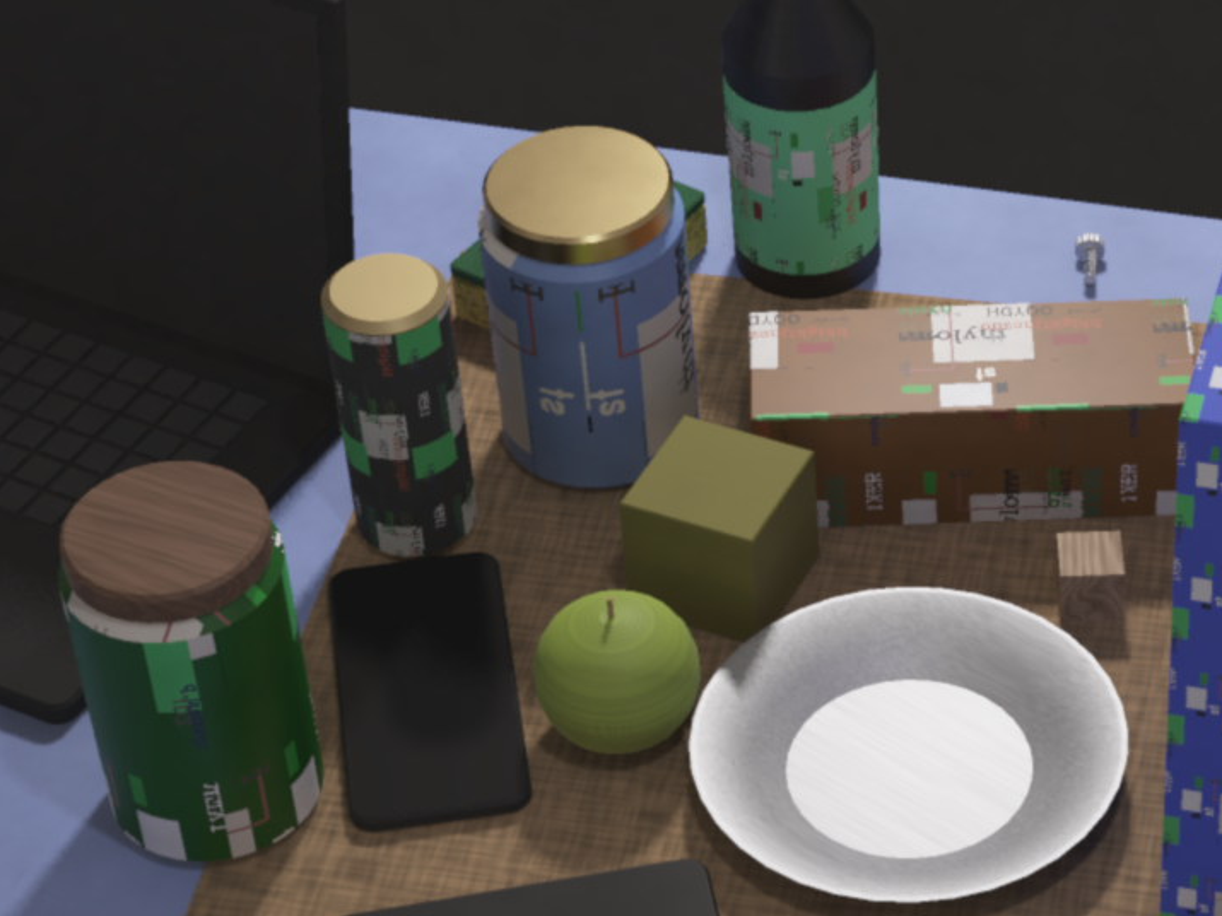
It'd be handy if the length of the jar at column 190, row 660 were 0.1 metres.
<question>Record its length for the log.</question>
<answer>0.16 metres</answer>
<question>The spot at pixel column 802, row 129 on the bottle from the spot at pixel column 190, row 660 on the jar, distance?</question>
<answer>0.42 metres</answer>
